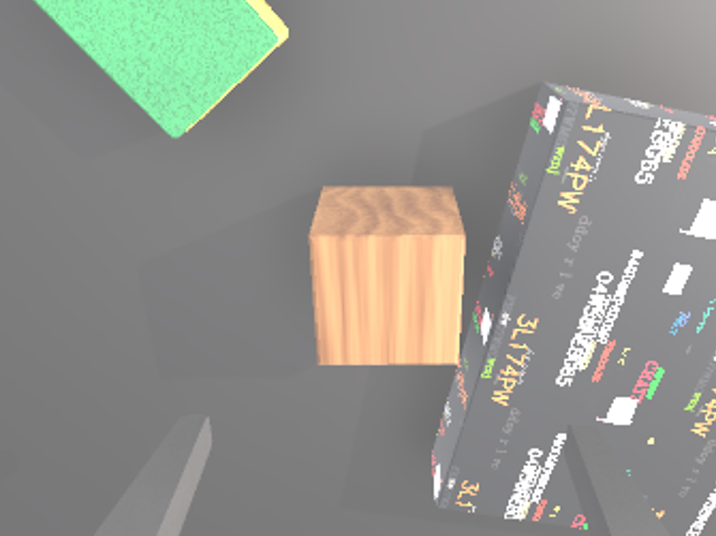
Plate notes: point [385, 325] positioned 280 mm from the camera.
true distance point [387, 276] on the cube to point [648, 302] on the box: 131 mm
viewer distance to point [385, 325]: 280 mm
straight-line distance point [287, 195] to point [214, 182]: 38 mm
